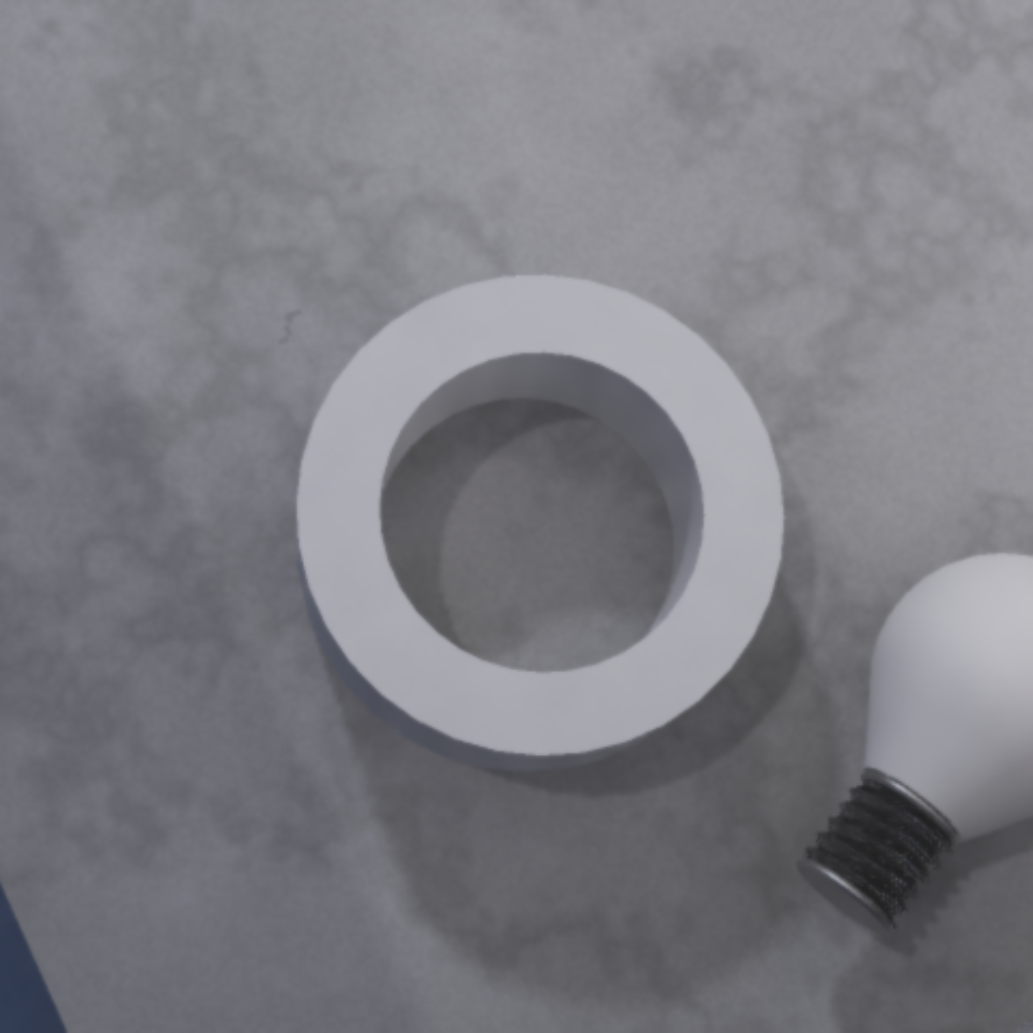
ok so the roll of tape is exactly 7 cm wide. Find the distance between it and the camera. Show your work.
True size ~ 7.0 cm (given)
Edges: (298, 524), (782, 524)
Size in the image = 782 - 298 = 484 px
Focal length ~ 2340 px
Distance from the camera = focal length * true size / size in the image = 2340 * 7.0 / 484 = 33.8 cm
